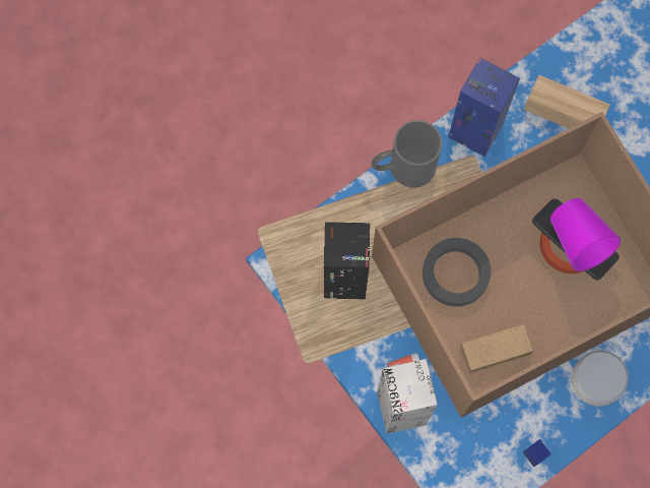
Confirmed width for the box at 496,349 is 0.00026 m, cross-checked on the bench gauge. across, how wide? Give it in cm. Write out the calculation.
0.00026 m can't be right, so I'll go by the picture.
Depth ≈ 200.0 cm
Edges: (492, 333), (501, 363)
Size in pixels = √((501 - 492)² + (363 - 333)²) = 31 px
Focal length ≈ 1260 px
True size = depth × size in pixels / focal length = 200.0 × 31 / 1260 = 4.9 cm
